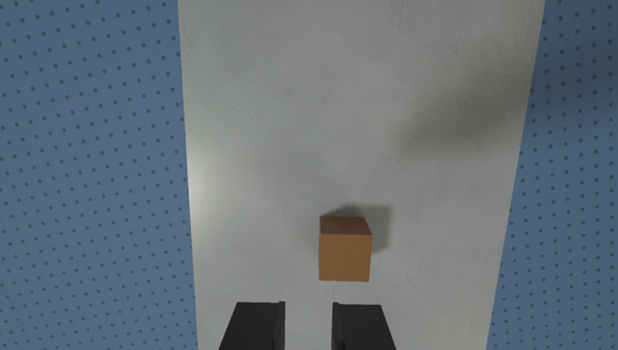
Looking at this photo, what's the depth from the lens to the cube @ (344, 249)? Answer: Approximately 191 millimetres
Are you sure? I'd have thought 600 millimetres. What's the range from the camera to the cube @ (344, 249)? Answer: Approximately 191 millimetres
